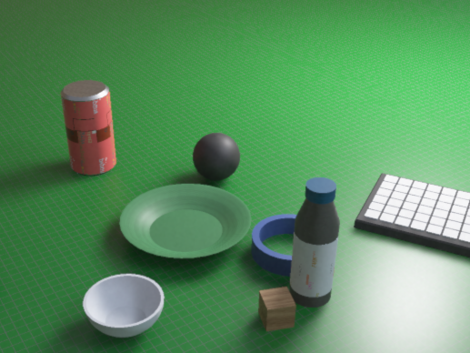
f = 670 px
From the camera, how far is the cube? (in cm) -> 67.8 cm.
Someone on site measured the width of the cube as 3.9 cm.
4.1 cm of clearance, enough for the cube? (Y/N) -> Y.
